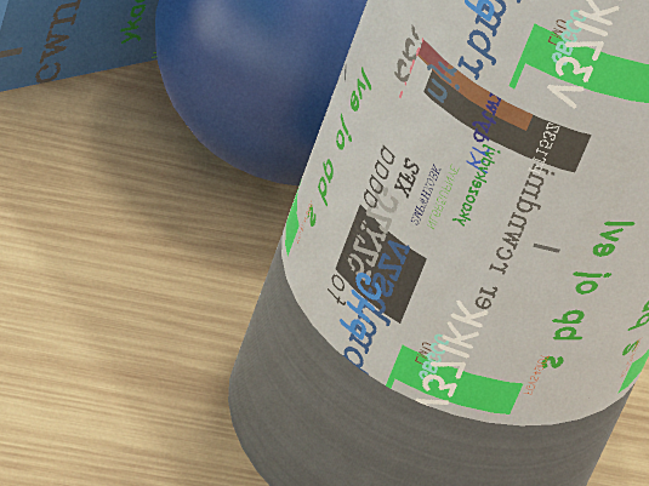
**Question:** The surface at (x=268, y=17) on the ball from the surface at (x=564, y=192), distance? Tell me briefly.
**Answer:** approx 11.4 centimeters

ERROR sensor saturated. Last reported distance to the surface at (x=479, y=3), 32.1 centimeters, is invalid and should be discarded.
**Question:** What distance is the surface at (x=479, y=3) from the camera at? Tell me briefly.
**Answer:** 52.4 centimeters, roughly.

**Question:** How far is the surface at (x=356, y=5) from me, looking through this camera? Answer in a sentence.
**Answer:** I'd estimate 63.1 centimeters.

